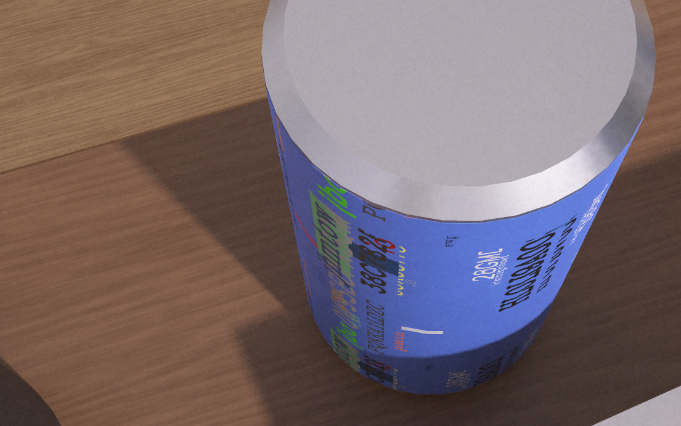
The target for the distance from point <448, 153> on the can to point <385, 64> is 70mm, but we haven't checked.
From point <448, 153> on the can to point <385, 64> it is 19mm.
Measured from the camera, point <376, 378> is 259mm away.
